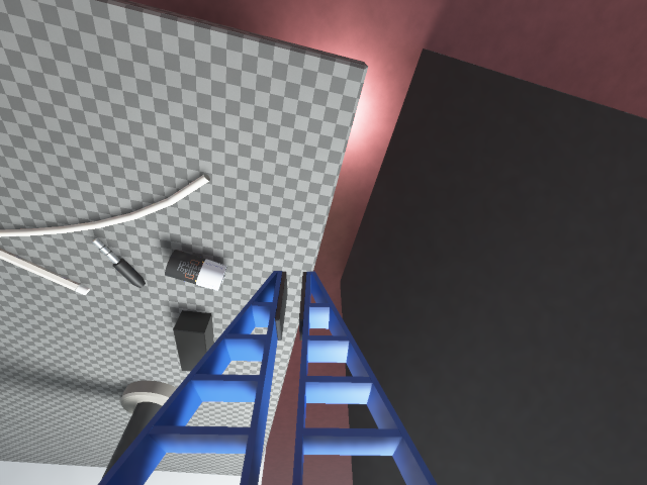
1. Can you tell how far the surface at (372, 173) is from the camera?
roughly 1.032 m
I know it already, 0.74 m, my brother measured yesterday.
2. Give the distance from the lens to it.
0.74 m
